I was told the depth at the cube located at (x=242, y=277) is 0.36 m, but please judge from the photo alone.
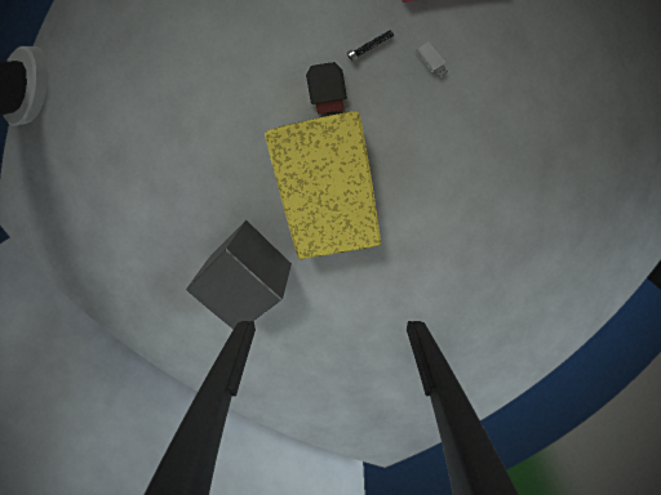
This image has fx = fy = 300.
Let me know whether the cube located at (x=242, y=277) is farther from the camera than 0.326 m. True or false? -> false
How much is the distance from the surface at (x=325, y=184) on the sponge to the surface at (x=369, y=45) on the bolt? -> approx. 0.107 m
